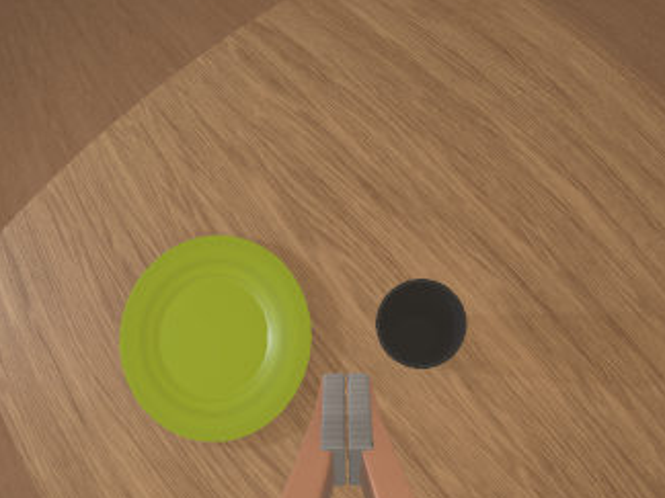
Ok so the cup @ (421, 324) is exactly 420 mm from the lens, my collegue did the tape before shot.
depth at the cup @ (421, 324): 420 mm
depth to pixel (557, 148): 463 mm
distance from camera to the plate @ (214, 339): 441 mm
